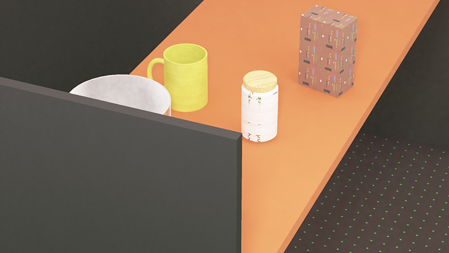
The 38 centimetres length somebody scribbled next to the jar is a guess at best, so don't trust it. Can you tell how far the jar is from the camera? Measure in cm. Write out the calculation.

Real size ≈ 14.0 cm
Endpoints: (258, 142), (260, 70)
Size in the image = sqrt((260 - 258)^2 + (142 - 70)^2) = 72 px
Focal length ≈ 1150 px
Depth = focal length * real size / size in the image = 1150 * 14.0 / 72 = 223.6 cm
